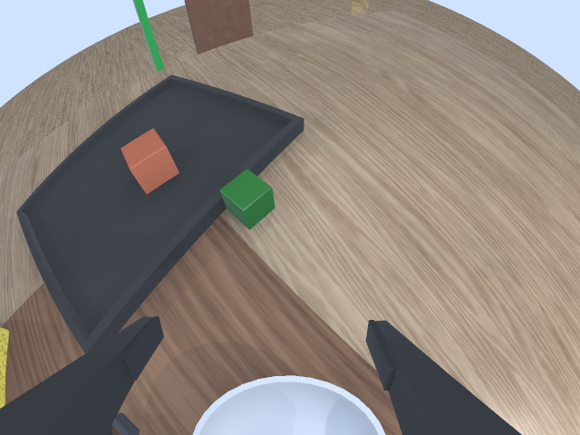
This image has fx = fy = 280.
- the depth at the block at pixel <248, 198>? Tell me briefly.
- The camera is 0.17 m from the block at pixel <248, 198>.
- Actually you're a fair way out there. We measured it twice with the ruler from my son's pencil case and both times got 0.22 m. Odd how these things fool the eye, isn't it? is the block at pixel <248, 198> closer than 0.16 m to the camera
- no
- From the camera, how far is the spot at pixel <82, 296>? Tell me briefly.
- That's 0.2 m.
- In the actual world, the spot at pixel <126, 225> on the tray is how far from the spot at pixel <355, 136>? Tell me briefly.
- I get 0.26 m.
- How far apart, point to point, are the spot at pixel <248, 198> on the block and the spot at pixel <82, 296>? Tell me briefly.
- It comes to 0.18 m.
